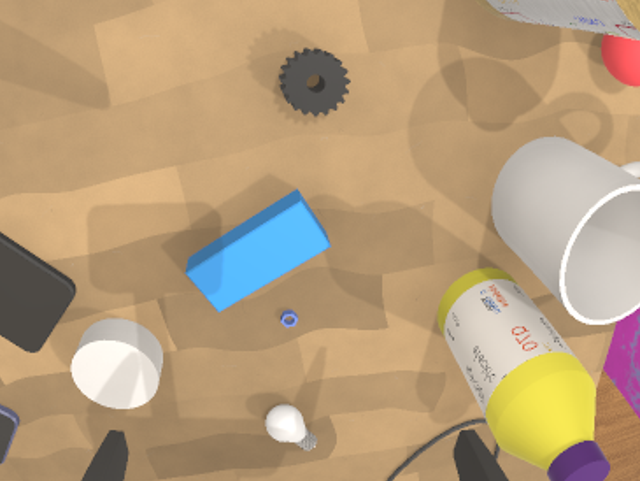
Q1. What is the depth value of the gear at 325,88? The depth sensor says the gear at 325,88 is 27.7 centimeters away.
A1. 27.7 centimeters

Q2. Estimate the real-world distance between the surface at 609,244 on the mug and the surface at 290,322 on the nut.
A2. 24.8 centimeters

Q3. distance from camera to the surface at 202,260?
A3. 31.6 centimeters

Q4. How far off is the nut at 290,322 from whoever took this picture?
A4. 36.8 centimeters

